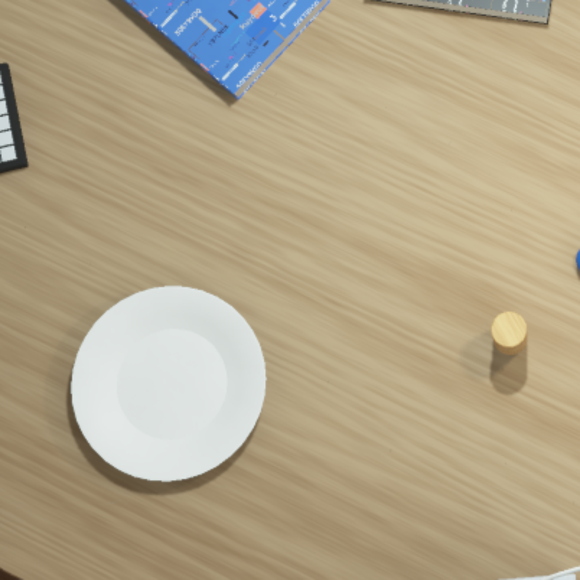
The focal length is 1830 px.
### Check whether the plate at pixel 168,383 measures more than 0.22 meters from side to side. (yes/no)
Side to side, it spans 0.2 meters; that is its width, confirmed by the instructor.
no

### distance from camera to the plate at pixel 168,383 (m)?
1.91 meters

